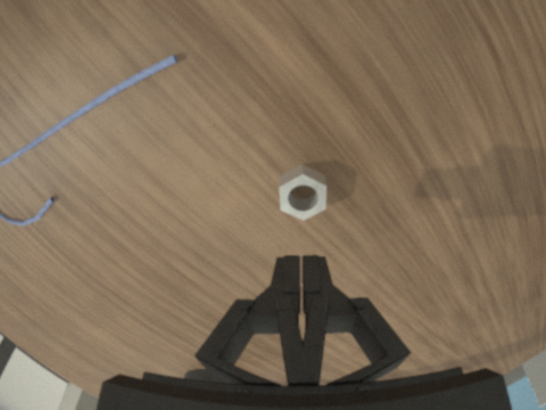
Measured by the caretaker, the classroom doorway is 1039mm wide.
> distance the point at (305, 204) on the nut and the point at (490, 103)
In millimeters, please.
131
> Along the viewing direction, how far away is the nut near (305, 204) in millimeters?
170
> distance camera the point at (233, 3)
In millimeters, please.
119
